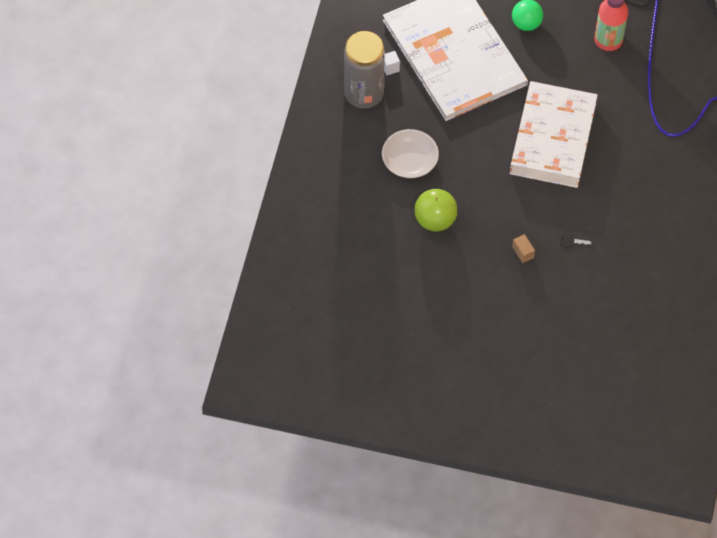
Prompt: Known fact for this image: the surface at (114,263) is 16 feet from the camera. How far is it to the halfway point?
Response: 8 feet.

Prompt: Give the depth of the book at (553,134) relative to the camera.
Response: Approx. 13.6 feet.

